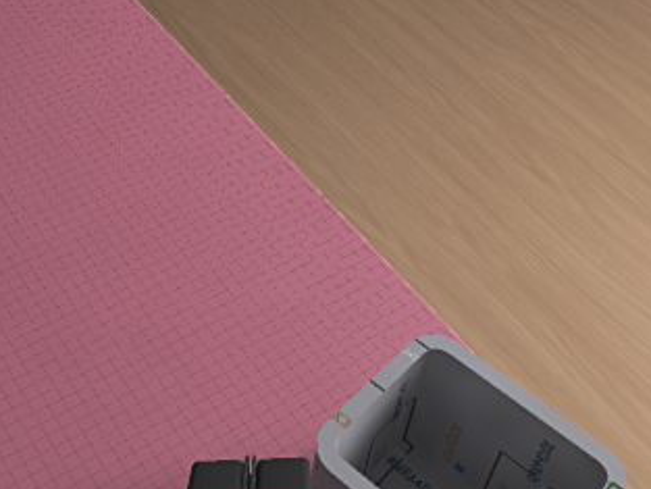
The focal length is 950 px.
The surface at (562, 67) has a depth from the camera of 2.167 m.
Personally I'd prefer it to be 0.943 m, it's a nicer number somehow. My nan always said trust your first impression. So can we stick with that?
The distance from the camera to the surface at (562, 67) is 2.167 m.
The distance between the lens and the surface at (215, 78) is 2.043 m.
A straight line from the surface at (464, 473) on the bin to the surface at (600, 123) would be 1.691 m long.
